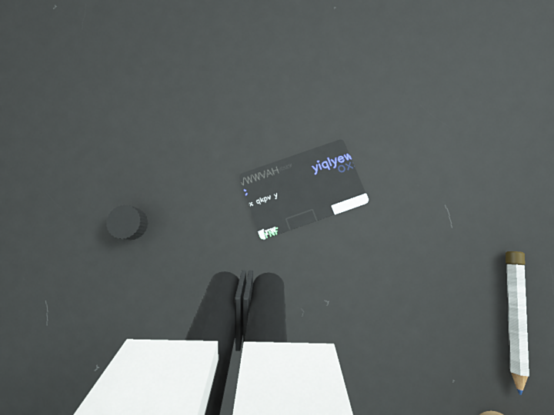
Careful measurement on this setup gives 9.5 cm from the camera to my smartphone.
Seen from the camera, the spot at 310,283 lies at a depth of 21.7 cm.
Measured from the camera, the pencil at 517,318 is 20.1 cm away.
